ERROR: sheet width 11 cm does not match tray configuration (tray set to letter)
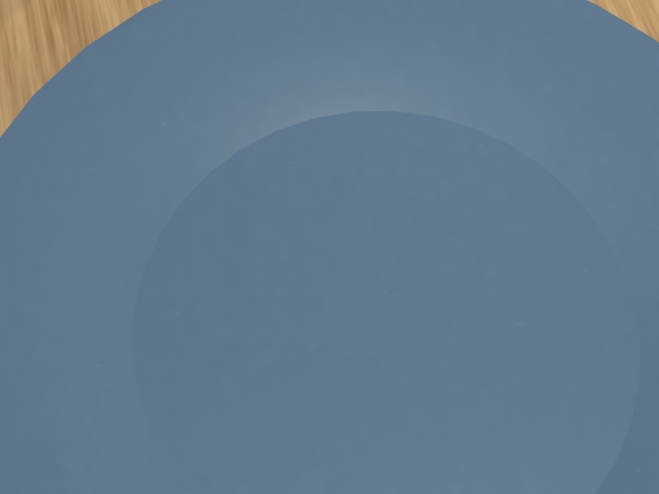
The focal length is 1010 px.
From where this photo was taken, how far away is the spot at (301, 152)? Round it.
32 cm

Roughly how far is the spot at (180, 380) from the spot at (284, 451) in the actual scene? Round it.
4 cm

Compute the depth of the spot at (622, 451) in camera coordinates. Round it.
28 cm

